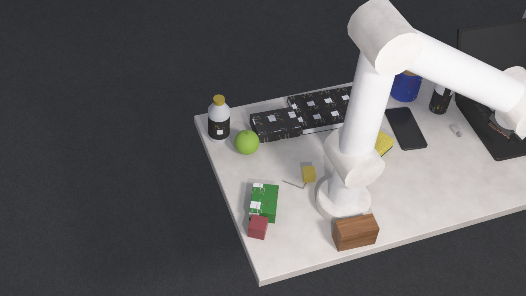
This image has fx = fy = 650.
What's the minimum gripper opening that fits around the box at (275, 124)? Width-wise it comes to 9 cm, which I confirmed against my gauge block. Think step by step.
Actual size ≈ 9.0 cm (given)
So the width is 9.0 cm.
